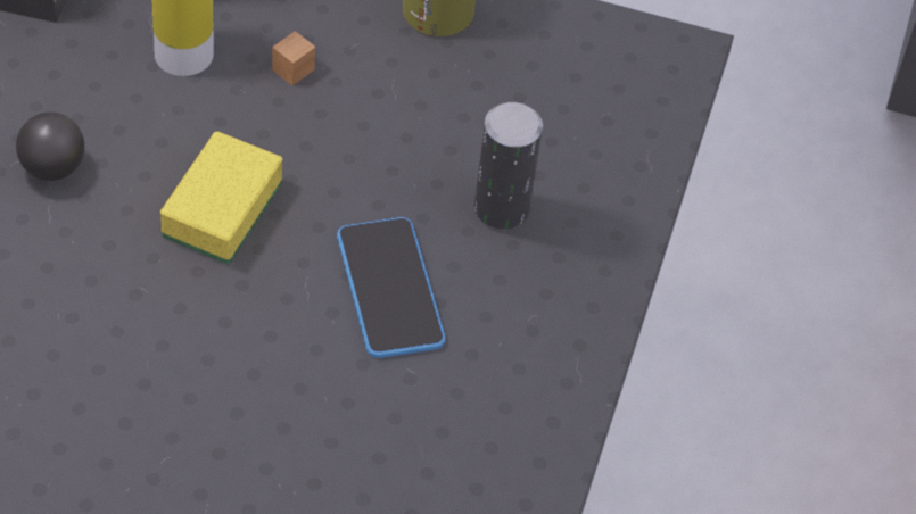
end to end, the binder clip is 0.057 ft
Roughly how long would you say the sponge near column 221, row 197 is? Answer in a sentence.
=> I make the sponge near column 221, row 197 about 0.4 ft.
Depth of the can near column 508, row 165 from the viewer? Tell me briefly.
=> Approximately 7 ft.
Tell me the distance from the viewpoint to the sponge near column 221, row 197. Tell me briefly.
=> Approximately 7.1 ft.
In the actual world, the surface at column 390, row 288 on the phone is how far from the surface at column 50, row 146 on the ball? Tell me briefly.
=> Approximately 1.2 ft.
